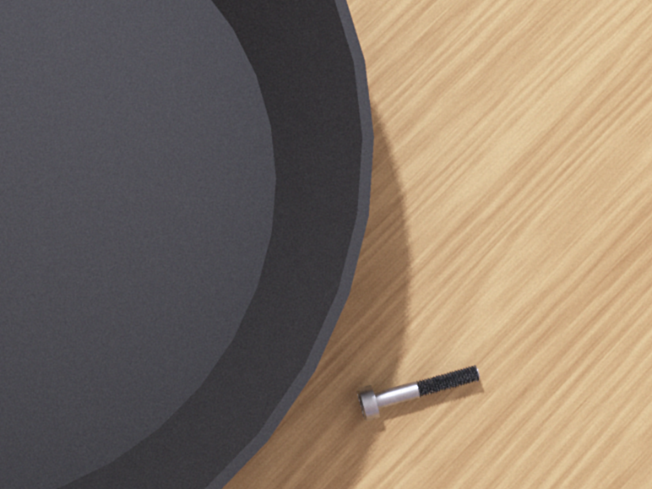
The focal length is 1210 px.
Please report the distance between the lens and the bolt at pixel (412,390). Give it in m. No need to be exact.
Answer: 0.34m
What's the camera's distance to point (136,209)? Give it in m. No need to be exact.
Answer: 0.35m
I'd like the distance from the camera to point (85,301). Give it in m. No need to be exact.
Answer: 0.35m
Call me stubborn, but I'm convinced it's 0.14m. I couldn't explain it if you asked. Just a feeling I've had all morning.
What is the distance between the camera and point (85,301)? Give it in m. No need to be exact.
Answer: 0.35m
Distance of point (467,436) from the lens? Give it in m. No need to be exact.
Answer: 0.34m
